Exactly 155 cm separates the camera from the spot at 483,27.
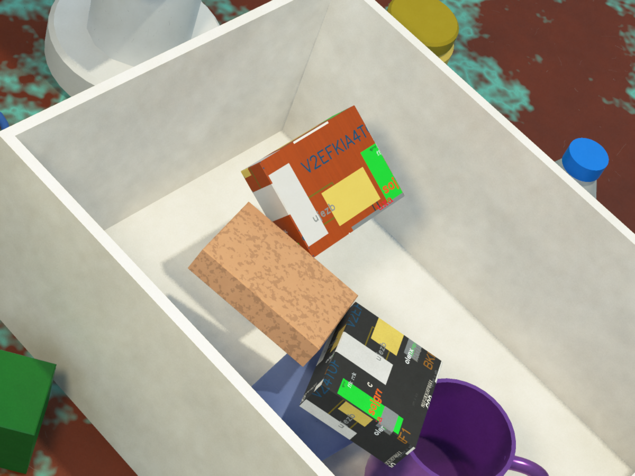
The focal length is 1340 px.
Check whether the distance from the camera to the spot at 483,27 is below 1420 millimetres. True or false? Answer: False
